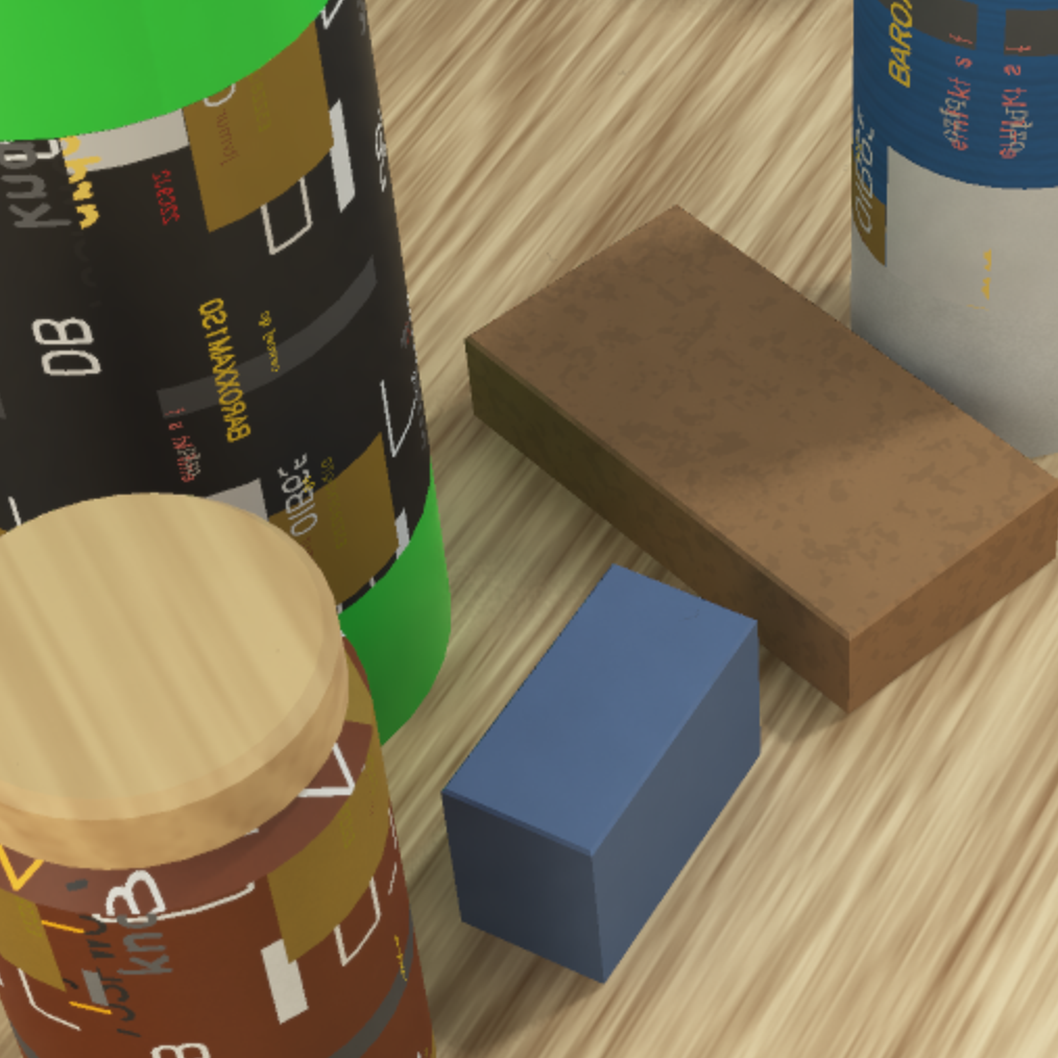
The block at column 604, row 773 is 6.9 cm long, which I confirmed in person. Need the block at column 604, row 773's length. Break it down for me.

True size = 6.9 cm, as given
So the length is 6.9 cm.
